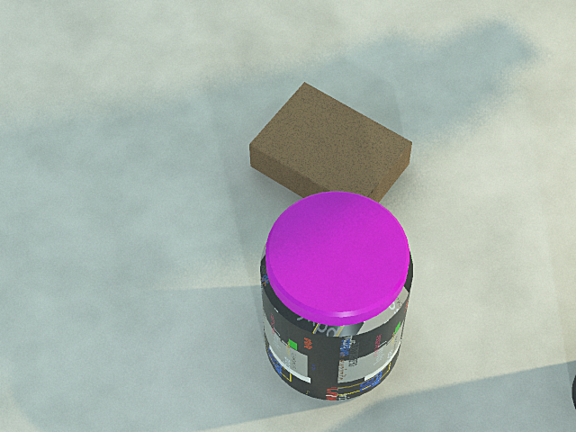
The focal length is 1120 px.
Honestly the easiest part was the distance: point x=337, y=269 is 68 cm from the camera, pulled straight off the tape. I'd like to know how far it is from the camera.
68 cm.
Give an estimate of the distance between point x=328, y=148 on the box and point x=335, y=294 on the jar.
20 cm.
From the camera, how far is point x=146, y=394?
77.9 cm.
